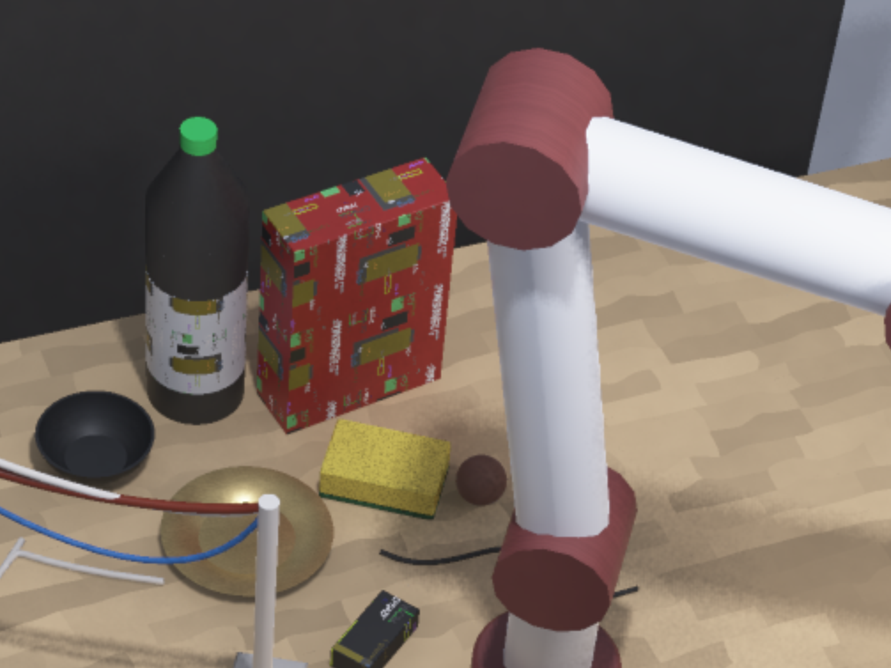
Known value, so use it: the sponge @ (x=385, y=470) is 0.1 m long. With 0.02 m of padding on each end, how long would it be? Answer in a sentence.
It works out to 0.14 m.
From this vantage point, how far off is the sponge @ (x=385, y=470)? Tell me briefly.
Depth: 2.42 m.
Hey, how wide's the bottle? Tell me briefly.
0.08 m
